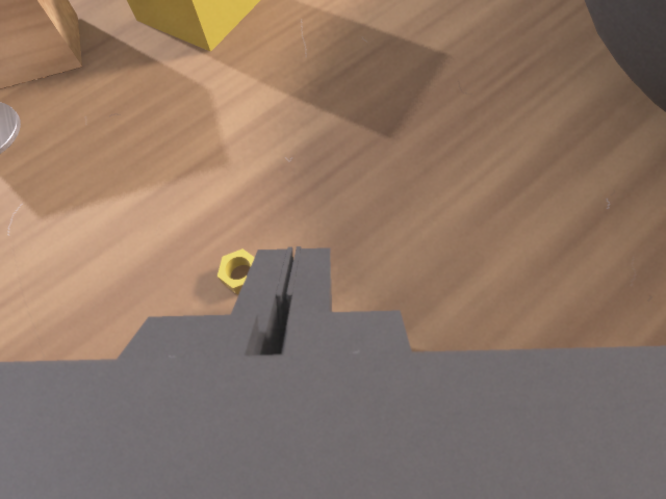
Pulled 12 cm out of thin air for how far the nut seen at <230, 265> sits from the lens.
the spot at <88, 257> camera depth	14 cm.
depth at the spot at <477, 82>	15 cm.
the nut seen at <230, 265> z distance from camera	13 cm.
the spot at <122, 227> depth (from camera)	14 cm.
